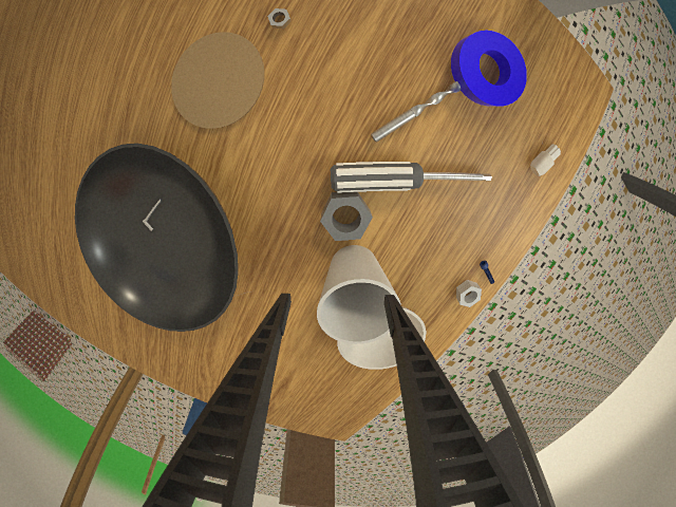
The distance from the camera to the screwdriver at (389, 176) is 0.217 m.
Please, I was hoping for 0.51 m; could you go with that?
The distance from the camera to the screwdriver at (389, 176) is 0.217 m.
